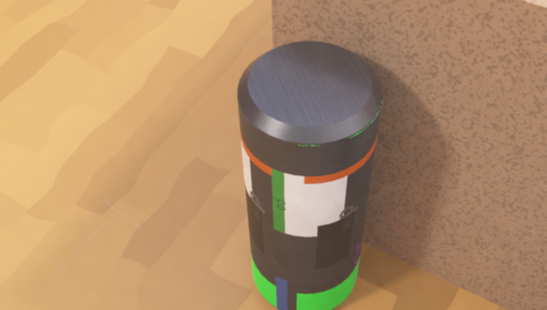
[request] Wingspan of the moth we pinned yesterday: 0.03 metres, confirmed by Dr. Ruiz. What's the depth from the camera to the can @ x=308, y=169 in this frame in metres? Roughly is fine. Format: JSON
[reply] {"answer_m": 0.24}
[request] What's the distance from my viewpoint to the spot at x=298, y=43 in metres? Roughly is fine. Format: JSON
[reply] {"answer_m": 0.25}
